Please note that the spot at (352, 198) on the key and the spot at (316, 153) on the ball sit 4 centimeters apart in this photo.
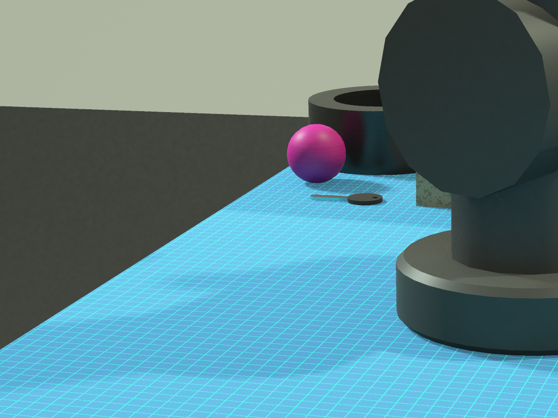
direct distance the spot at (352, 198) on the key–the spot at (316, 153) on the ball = 4 centimeters
